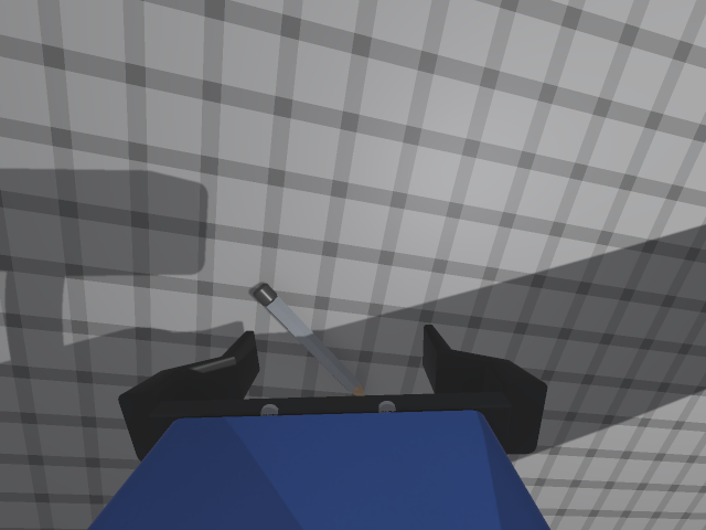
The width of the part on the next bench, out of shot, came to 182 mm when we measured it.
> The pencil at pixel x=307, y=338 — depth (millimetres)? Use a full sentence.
The camera is separated from the pencil at pixel x=307, y=338 by 134 mm.
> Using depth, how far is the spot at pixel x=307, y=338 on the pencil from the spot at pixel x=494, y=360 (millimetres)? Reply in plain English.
Straight-line distance, the spot at pixel x=307, y=338 on the pencil to the spot at pixel x=494, y=360: 86 mm.
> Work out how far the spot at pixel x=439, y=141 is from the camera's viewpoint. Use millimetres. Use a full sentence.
The camera is separated from the spot at pixel x=439, y=141 by 123 mm.
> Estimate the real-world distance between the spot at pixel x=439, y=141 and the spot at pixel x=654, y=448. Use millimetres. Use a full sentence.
A straight line from the spot at pixel x=439, y=141 to the spot at pixel x=654, y=448 would be 278 mm long.
